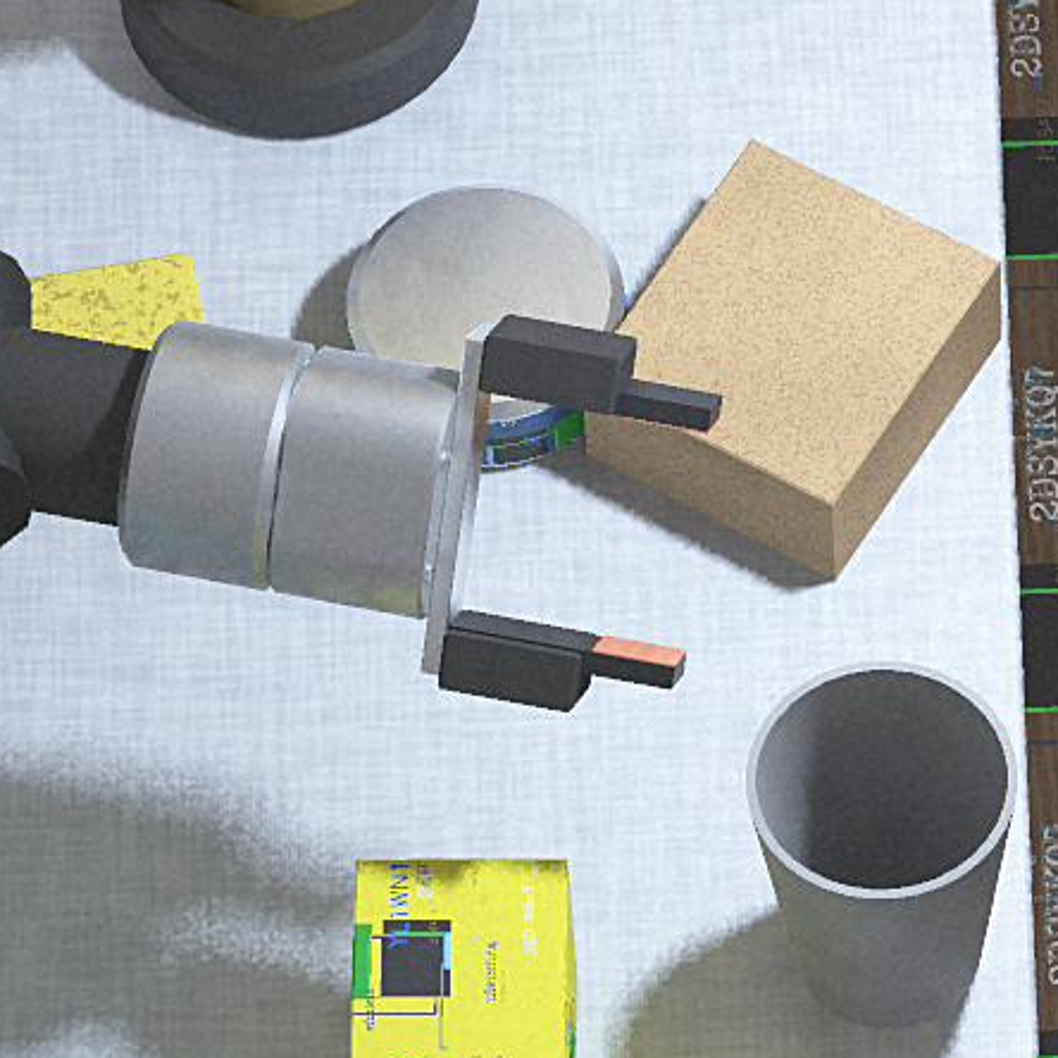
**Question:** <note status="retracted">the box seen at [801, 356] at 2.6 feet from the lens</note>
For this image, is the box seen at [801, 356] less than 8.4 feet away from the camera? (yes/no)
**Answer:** No.

